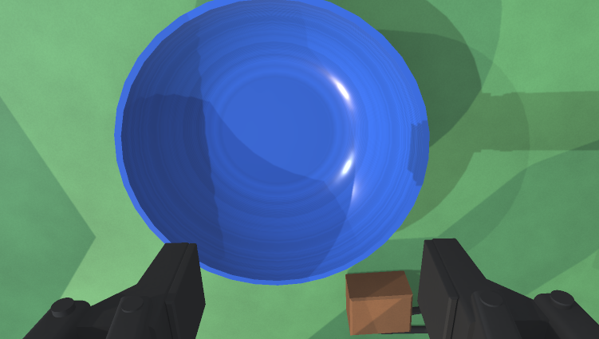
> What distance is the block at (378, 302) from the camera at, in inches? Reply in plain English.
The z-distance from the camera to the block at (378, 302) is 10 inches.
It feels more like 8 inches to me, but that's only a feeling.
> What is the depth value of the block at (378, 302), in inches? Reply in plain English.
The block at (378, 302) sits 10 inches from the camera.
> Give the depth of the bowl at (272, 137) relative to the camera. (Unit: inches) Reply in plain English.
The depth at the bowl at (272, 137) is 10 inches.
